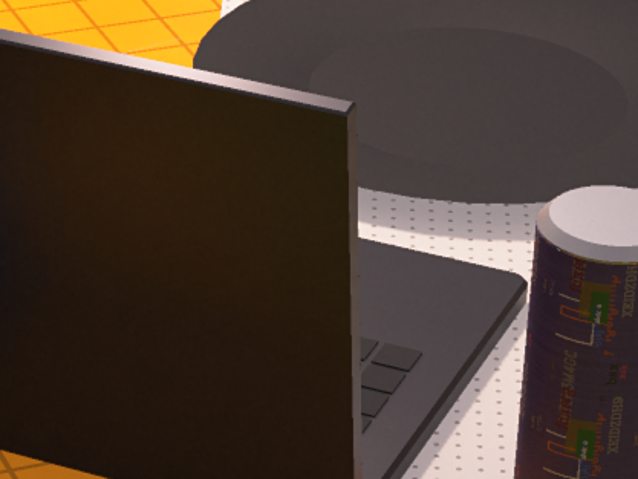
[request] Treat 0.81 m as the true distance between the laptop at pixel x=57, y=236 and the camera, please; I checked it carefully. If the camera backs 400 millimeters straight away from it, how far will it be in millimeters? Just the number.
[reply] 1210
